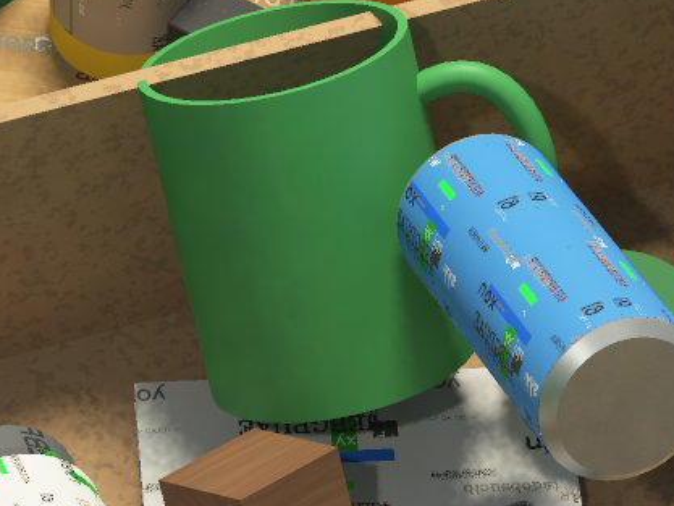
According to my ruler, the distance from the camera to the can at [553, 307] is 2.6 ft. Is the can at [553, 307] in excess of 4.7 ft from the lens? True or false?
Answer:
False.
